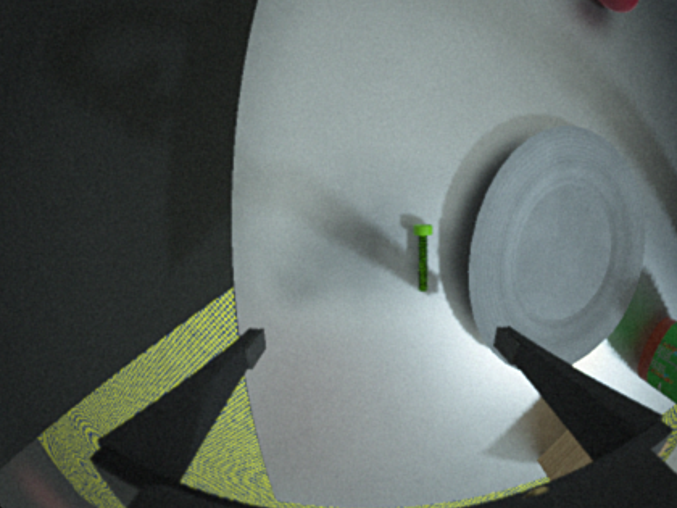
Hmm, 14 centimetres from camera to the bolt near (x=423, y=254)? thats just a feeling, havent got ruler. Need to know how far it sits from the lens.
12.9 centimetres

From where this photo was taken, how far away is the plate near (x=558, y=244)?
12.5 centimetres

